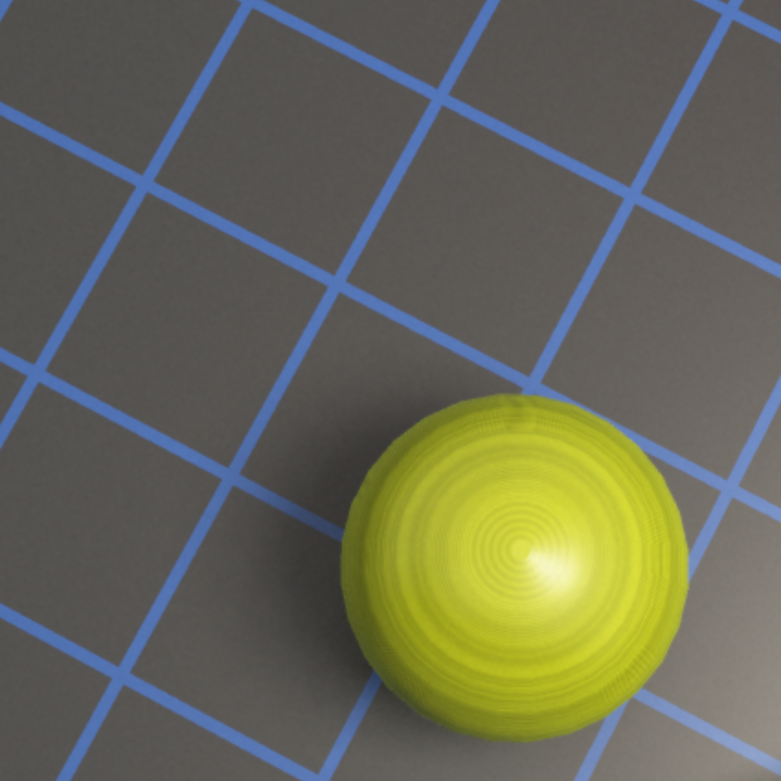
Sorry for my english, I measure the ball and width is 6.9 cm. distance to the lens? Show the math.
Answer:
Real size = 6.9 cm (your figure)
Endpoints: (342, 567), (686, 567)
Size in the image = 686 − 342 = 344 px
Focal length ≈ 2250 px
Distance = focal length × real size ÷ size in the image = 2250 × 6.9 ÷ 344 = 45.1 cm
